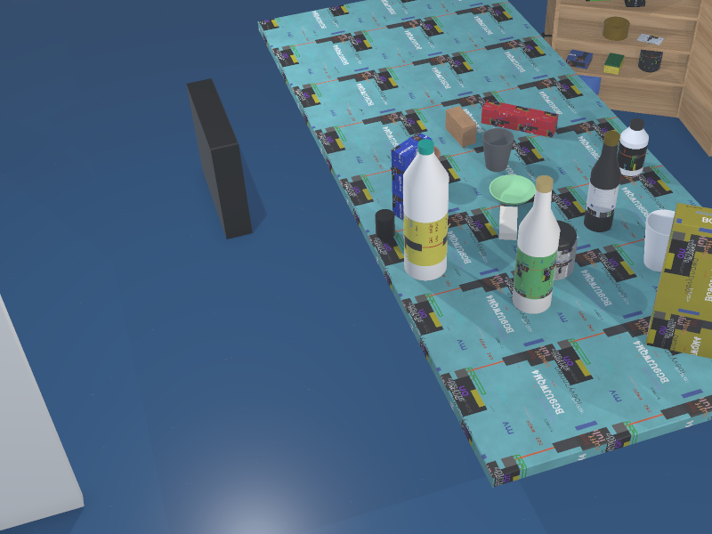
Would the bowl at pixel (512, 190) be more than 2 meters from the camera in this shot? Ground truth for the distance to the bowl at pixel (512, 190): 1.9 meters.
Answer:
no
